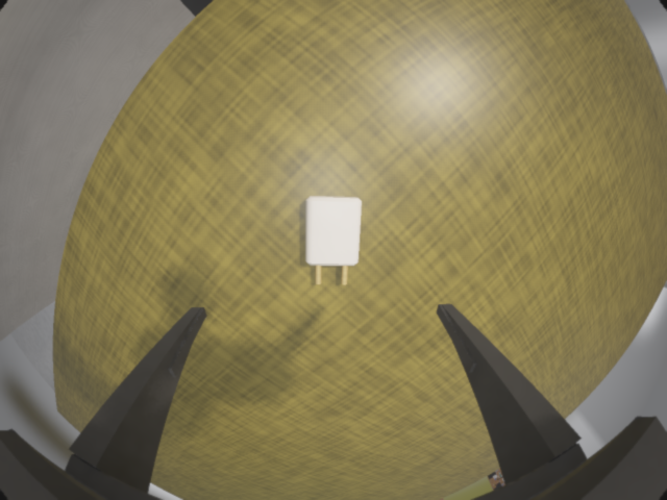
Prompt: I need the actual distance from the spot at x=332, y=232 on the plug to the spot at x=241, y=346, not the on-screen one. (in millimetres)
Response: approximately 136 millimeters

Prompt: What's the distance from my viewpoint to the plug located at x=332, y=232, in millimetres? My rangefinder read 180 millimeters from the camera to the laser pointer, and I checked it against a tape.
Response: approximately 167 millimeters

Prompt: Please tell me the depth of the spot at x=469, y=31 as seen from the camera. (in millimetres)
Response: approximately 133 millimeters

